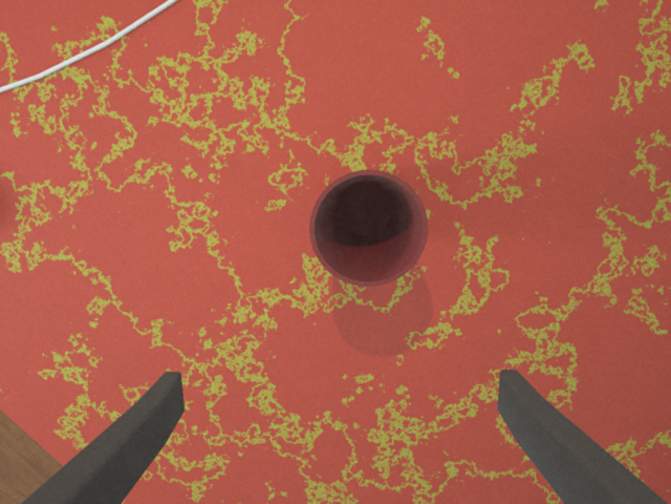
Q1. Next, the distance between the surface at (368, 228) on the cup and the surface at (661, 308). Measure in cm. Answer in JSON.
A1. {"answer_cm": 25}

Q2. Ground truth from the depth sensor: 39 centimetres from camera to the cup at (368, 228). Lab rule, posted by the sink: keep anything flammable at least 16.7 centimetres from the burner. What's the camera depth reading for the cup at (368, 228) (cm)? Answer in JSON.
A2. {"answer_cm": 39}

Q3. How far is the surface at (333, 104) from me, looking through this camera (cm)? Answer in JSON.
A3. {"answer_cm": 37.4}

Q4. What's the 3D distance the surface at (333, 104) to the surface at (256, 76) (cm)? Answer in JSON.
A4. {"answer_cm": 6.3}

